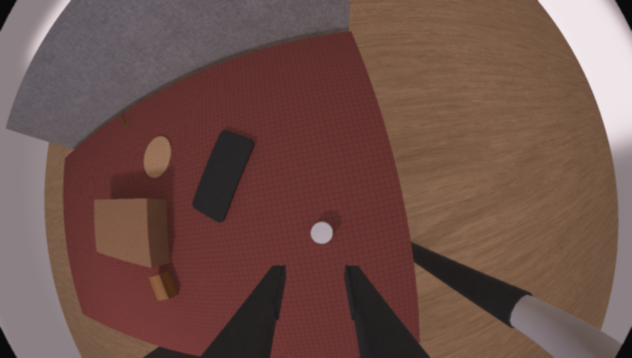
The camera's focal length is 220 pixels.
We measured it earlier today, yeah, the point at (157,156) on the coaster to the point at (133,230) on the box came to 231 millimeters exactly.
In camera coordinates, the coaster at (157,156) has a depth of 534 millimeters.
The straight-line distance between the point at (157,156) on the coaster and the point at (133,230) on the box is 231 millimeters.
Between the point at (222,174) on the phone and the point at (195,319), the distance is 436 millimeters.
